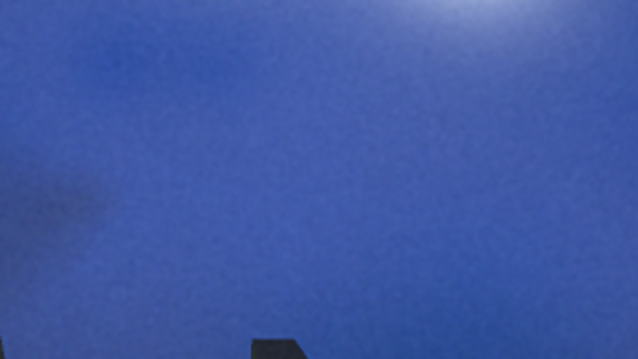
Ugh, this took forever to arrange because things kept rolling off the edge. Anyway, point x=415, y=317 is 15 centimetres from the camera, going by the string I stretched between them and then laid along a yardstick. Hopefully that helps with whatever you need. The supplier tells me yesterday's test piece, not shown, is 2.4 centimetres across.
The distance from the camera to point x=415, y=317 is 15 centimetres.
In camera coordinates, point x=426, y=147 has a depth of 13 centimetres.
